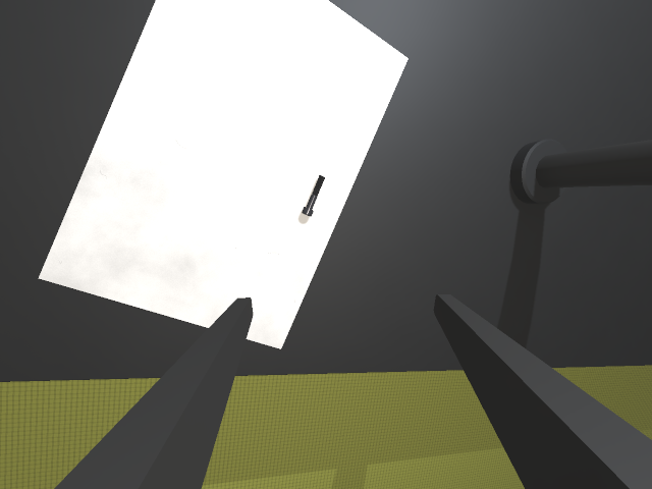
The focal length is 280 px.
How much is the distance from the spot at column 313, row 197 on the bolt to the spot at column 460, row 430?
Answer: about 170.1 cm
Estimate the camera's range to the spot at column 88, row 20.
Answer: about 25.3 cm
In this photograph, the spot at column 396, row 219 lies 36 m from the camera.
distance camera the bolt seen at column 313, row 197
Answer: about 31.7 cm
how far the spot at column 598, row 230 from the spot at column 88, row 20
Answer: about 72.4 cm
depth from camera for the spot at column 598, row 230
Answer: about 45.9 cm
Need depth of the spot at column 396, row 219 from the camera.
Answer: That 36 m doesn't fit this picture. I'd estimate 36 cm.
